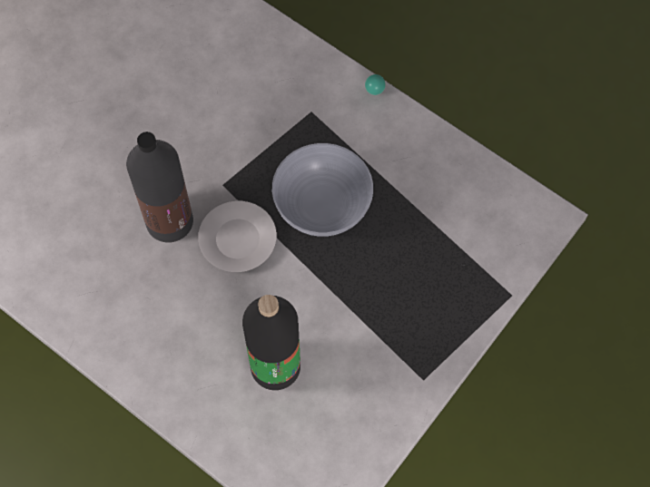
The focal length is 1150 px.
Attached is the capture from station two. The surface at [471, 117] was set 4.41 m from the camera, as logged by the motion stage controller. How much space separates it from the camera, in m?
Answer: 4.41
